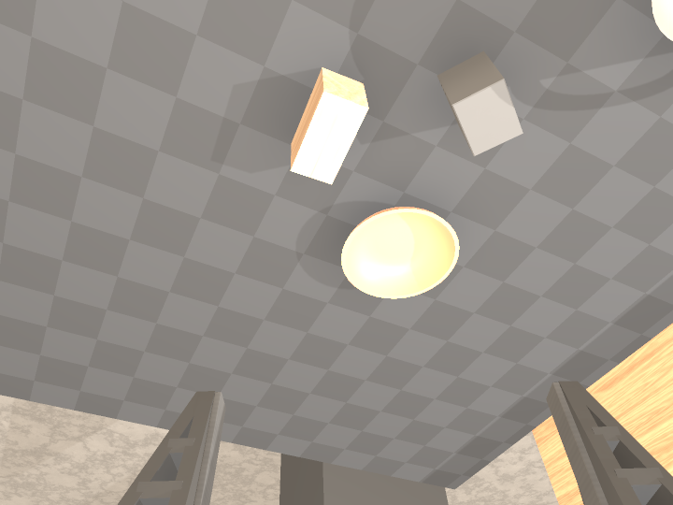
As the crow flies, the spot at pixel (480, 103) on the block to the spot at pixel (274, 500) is 2180mm.
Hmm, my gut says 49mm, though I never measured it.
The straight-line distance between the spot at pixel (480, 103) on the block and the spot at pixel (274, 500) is 2180mm.
